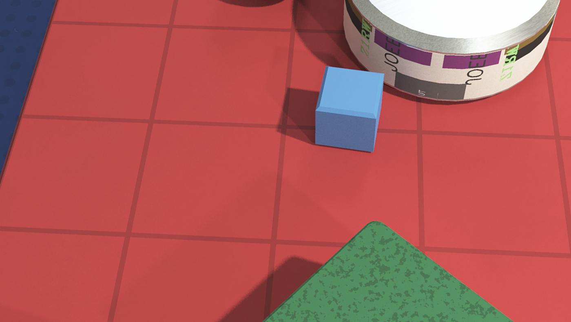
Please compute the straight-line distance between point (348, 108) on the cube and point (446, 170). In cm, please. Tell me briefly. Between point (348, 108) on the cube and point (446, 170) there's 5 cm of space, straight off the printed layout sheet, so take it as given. 5 cm
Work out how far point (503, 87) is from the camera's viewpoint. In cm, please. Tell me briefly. The depth is 39.9 cm.
